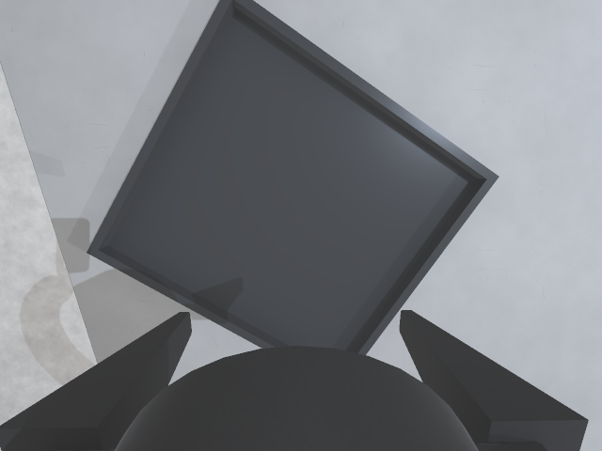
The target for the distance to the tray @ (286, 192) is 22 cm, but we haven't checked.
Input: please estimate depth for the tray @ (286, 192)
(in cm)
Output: 27 cm
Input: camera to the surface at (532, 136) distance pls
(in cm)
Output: 27 cm
